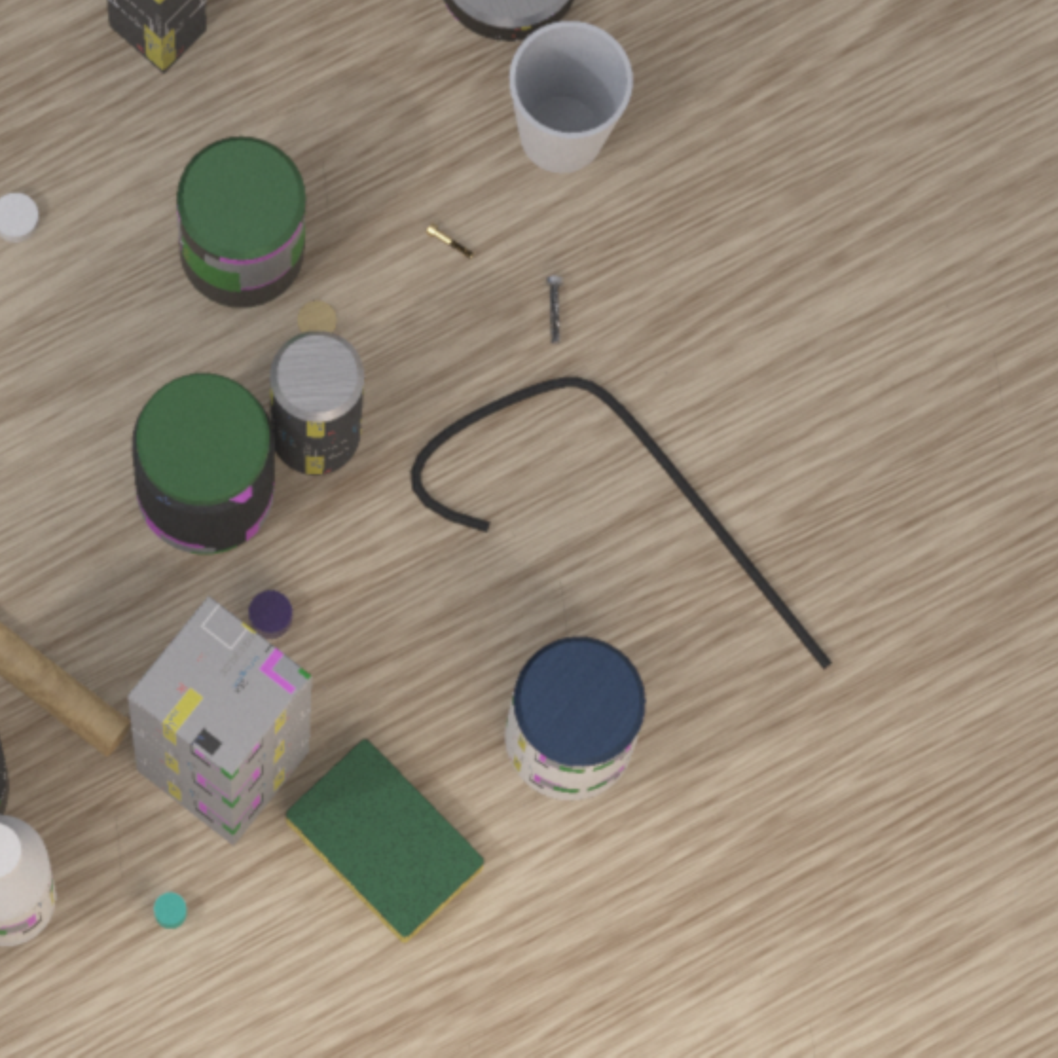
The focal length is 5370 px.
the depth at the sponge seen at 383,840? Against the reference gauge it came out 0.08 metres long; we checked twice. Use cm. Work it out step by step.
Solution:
Real size = 8.0 cm (given)
Endpoints: (322, 775), (446, 904)
Size in the image = √((446 − 322)² + (904 − 775)²) = 179 px
Depth = focal length × real size / size in the image = 5370 × 8.0 / 179 = 240.0 cm
